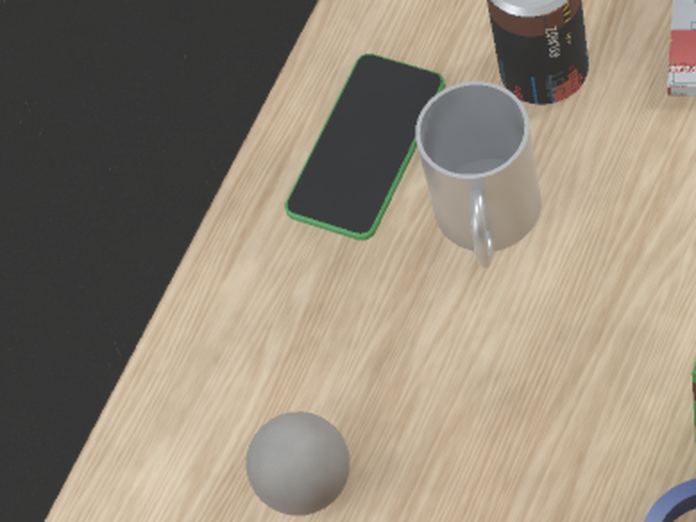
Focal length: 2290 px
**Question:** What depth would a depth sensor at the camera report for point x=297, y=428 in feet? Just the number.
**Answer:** 5

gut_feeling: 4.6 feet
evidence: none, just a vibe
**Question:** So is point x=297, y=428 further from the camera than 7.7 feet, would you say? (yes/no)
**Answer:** no

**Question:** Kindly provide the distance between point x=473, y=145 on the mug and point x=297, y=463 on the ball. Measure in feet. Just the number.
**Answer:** 0.9

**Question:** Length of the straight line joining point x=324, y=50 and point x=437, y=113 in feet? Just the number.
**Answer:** 0.6

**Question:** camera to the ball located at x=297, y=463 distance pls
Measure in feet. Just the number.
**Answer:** 4.9

